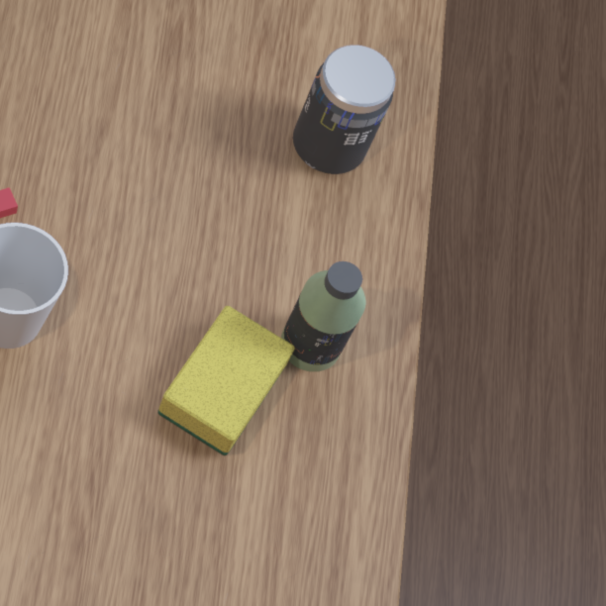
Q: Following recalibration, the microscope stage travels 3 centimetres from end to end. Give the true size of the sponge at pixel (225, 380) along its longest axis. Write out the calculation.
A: Distance ≈ 162.8 cm
Opposite edges: (189, 433), (260, 326)
Size in pixels = √((260 - 189)² + (433 - 326)²) = 128 px
Focal length ≈ 1870 px
True size = distance × size in pixels / focal length = 162.8 × 128 / 1870 = 11.1 cm
